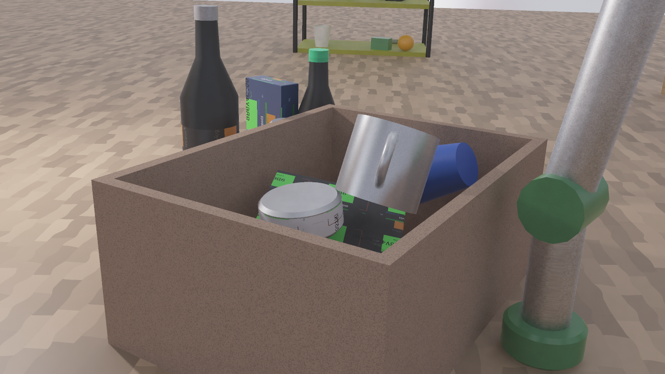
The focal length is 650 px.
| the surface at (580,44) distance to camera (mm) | 3041 |
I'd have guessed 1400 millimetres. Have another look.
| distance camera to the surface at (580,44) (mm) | 3041 |
